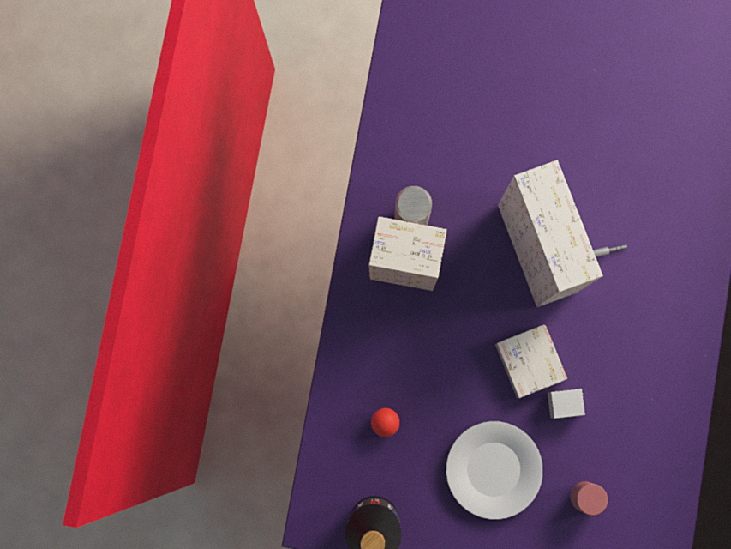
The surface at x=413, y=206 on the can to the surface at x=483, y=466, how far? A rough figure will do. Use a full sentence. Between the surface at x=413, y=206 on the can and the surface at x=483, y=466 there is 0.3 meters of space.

Measured in 3D, the distance from the surface at x=413, y=206 on the can to the surface at x=483, y=466 is 0.3 meters.

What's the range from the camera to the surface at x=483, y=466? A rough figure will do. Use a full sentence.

Along the camera's viewing axis, the surface at x=483, y=466 is 1.2 meters out.

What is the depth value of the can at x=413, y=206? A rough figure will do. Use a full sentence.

In camera coordinates, the can at x=413, y=206 has a depth of 1.2 meters.

